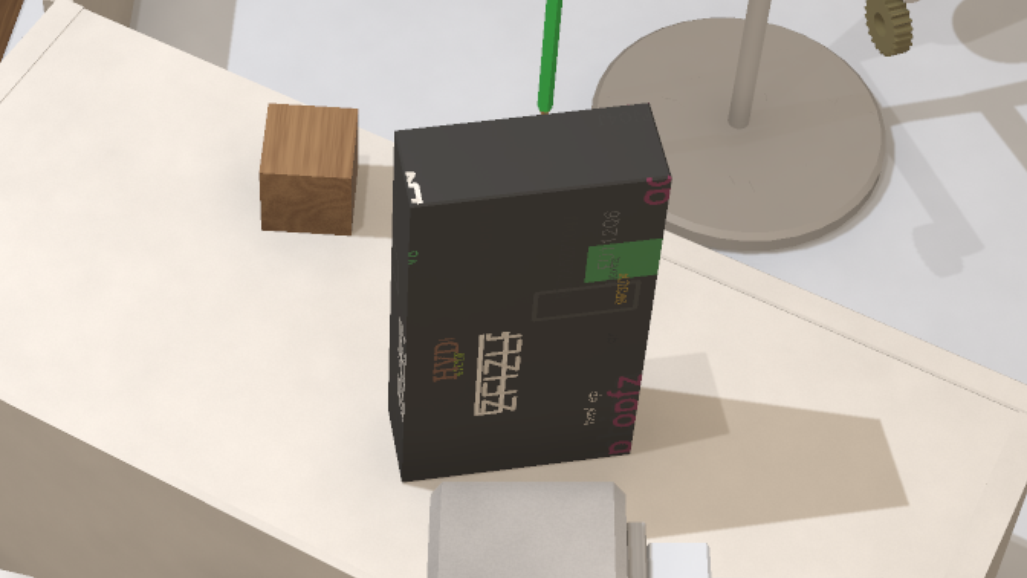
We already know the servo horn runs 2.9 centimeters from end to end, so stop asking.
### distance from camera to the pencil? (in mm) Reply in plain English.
The pencil sits about 1171mm away.

